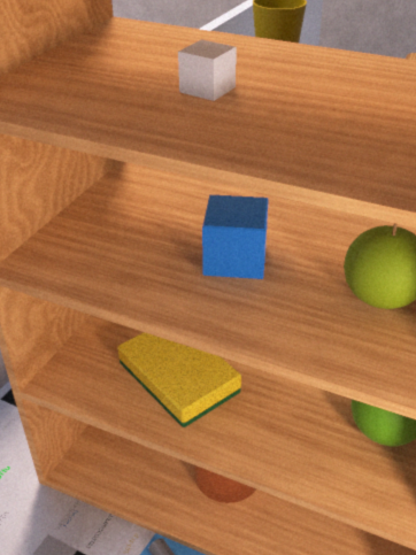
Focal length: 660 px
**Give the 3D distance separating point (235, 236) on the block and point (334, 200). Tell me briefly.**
approx 15.7 centimetres

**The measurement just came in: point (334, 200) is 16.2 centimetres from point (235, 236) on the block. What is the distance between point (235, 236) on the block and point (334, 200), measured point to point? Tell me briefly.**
16.2 centimetres

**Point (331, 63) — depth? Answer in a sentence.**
The camera is 53.6 centimetres from point (331, 63).

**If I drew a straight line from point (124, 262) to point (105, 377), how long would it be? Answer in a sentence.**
It comes to 15.4 centimetres.

